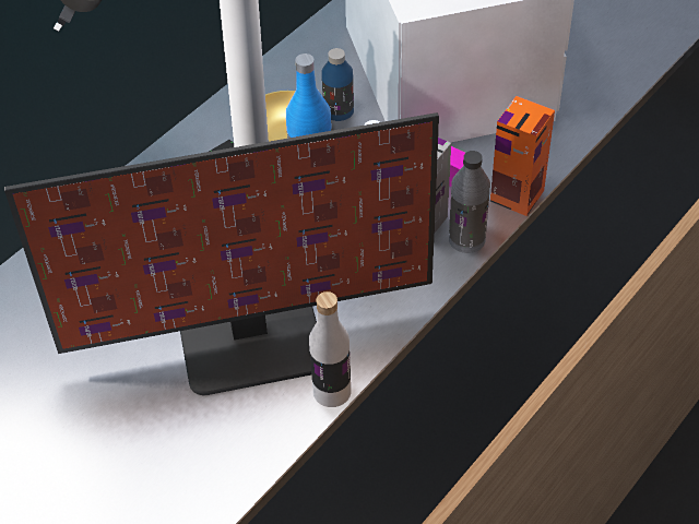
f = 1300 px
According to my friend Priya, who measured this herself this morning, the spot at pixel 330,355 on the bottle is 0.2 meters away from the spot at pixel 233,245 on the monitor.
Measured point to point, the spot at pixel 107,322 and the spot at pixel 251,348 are 0.2 meters apart.
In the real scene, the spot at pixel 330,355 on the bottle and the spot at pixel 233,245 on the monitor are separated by 0.2 meters, point to point.
